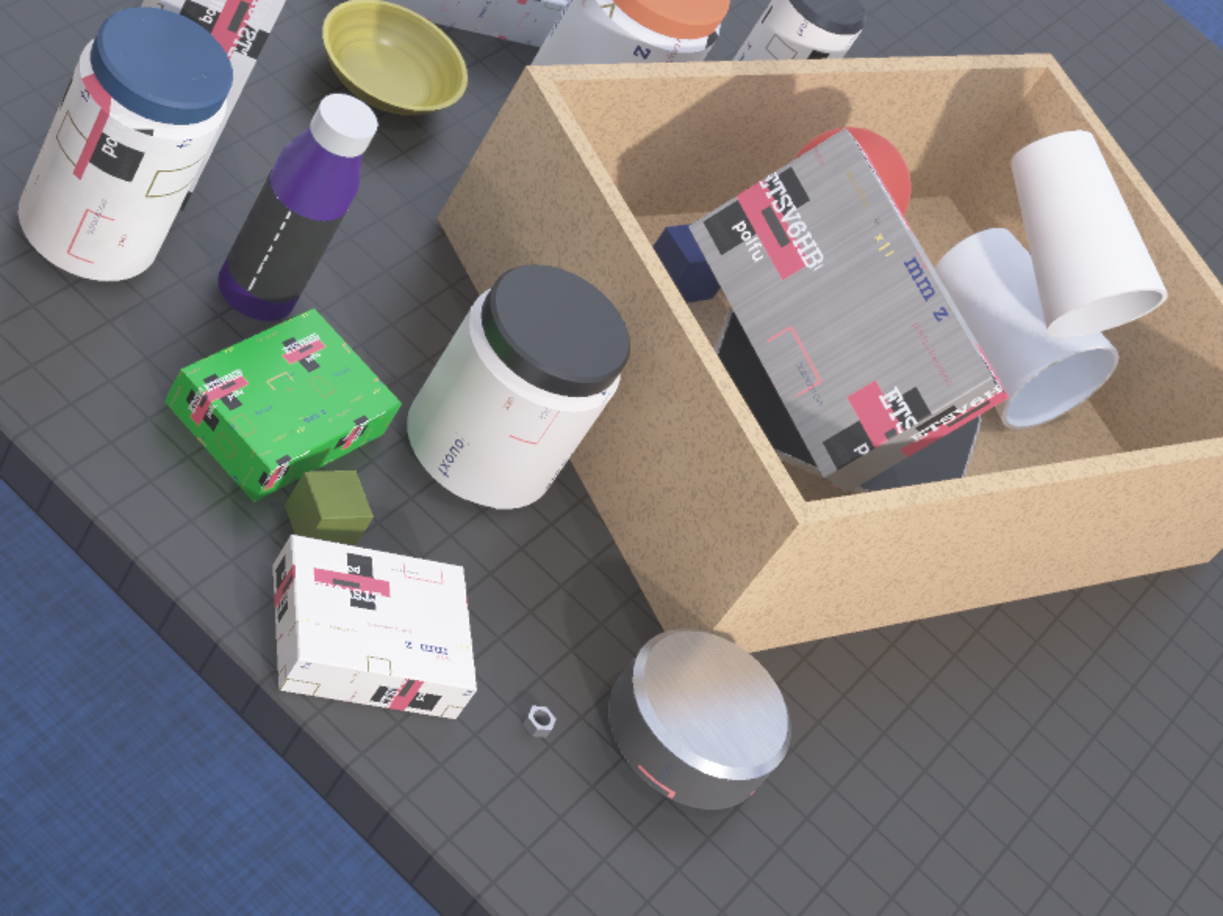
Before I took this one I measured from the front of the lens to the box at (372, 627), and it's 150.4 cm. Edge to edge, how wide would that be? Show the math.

Distance from the camera ~ 150.4 cm, as given
Edges: (276, 610), (472, 643)
Size in pixels = sqrt((472 - 276)**2 + (643 - 610)**2) = 199 px
Focal length ~ 2590 px
Real size = distance from the camera * size in pixels / focal length = 150.4 * 199 / 2590 = 11.6 cm
